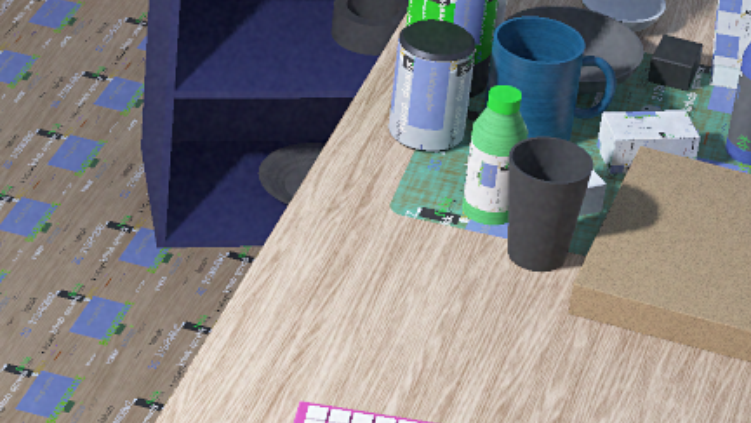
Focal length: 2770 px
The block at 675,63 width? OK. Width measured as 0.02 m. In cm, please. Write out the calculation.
Actual size ≈ 2.0 cm (your figure)
Answer: 2.0 cm
